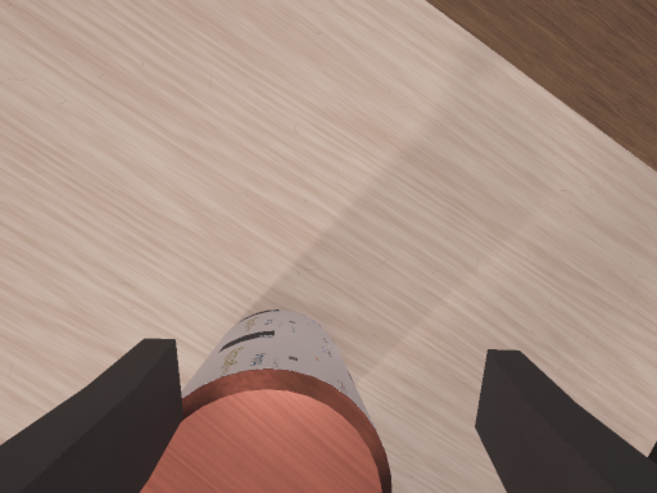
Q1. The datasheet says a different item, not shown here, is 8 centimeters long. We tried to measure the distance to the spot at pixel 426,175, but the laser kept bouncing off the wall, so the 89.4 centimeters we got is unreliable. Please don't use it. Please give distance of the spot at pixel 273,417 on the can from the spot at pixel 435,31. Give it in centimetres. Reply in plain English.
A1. I'd say 22.8 centimeters.

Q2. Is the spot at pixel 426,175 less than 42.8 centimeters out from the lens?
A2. Yes.

